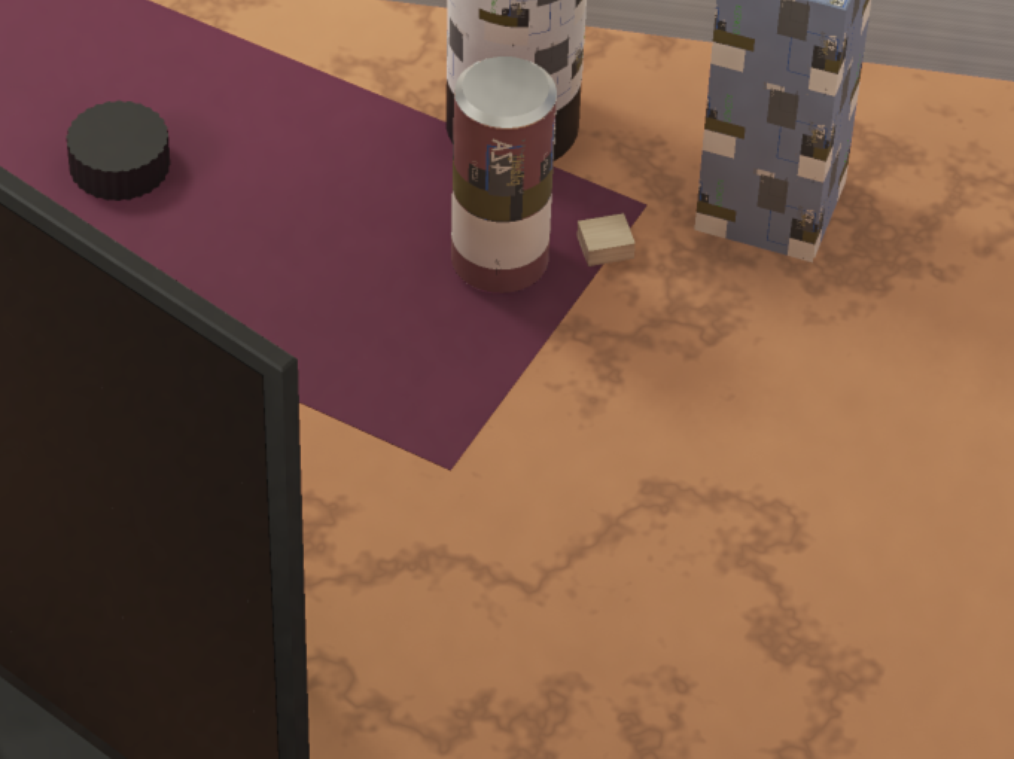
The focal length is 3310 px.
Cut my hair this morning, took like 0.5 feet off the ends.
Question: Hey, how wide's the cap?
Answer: 0.2 feet

